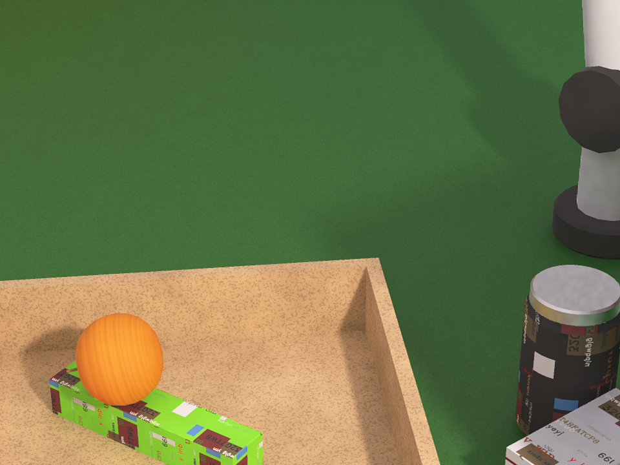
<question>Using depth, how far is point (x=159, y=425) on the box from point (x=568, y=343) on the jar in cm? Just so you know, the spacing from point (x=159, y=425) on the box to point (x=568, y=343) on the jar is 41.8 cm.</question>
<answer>41.8 centimetres</answer>
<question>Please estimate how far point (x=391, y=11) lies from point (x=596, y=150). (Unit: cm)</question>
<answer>87.5 centimetres</answer>
